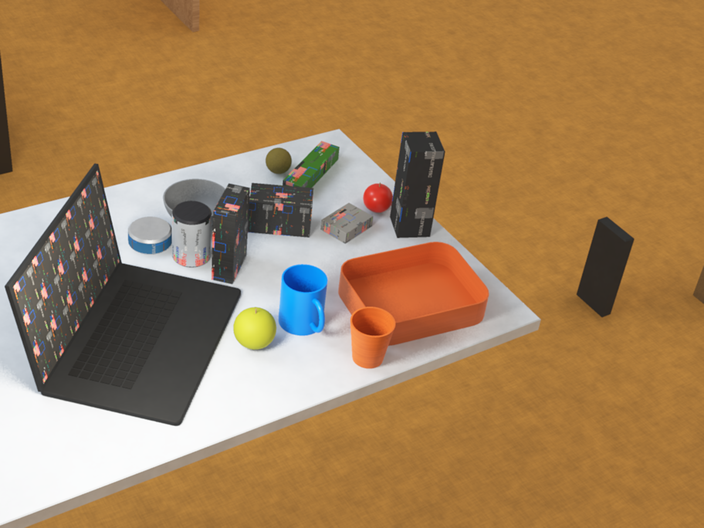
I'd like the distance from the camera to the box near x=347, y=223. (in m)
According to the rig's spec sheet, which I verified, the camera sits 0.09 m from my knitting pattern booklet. It's 2.3 m away.
